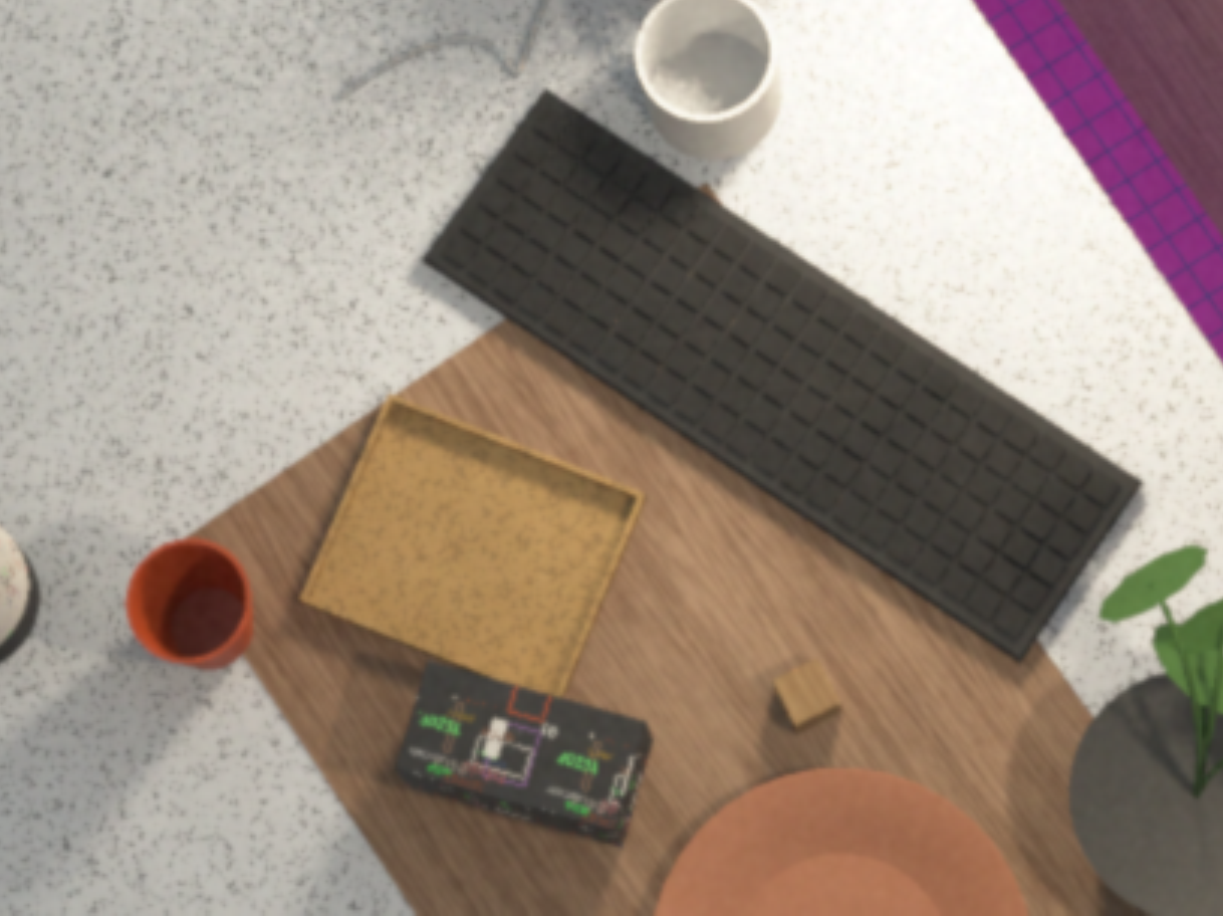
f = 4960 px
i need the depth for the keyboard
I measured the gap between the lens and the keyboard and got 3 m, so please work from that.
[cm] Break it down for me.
Depth ≈ 300.0 cm (given)
There's nothing to calculate: the depth is 300.0 cm.
